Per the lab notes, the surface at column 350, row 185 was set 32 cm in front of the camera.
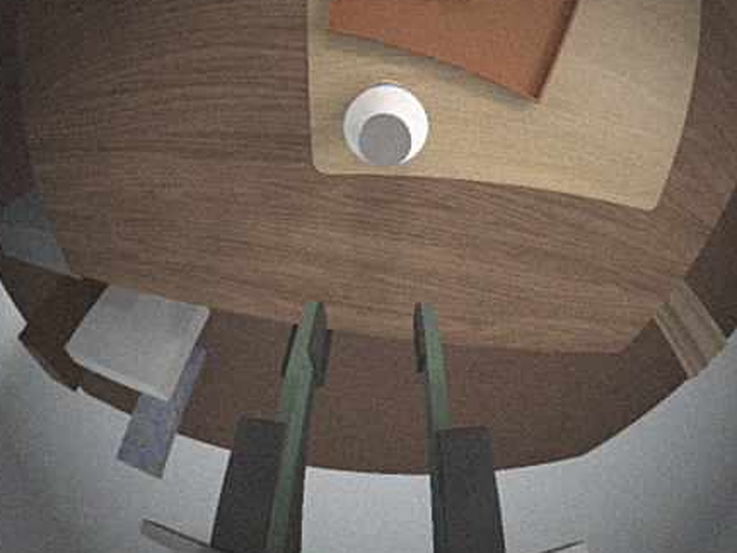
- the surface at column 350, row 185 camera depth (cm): 32
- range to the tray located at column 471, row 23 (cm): 19
